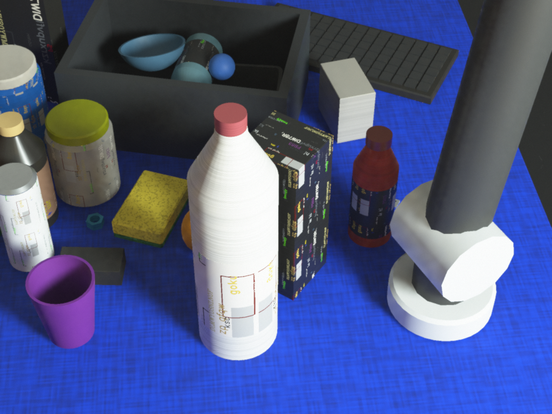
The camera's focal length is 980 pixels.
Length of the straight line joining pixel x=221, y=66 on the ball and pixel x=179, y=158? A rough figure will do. 13 centimeters
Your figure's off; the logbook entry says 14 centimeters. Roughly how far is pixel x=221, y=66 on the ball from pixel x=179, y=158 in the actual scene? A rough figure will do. 14 centimeters
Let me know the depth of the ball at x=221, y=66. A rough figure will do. 133 centimeters
